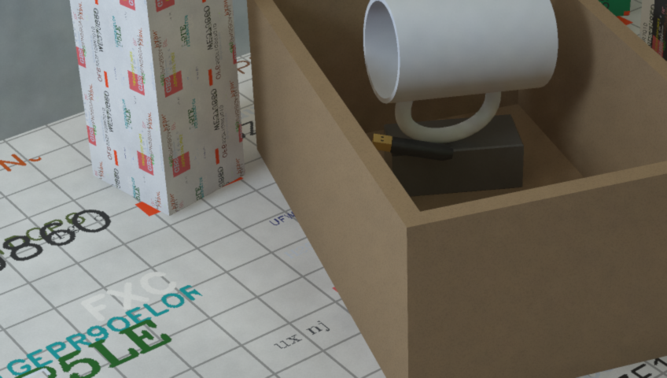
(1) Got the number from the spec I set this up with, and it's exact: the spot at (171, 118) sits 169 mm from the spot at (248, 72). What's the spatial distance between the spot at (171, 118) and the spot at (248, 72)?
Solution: 169 mm
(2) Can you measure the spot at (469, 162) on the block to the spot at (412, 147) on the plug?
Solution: 34 mm
